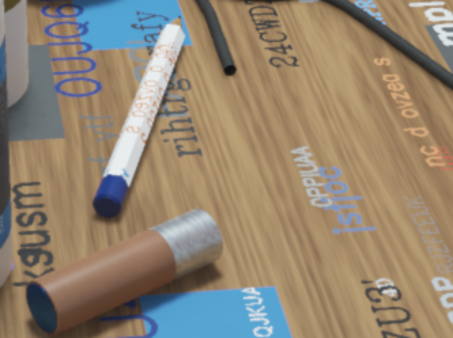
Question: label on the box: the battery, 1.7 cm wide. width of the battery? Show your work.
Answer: Actual span ≈ 1.7 cm (as stated)
No estimate is needed, so the answer is 1.7 cm.
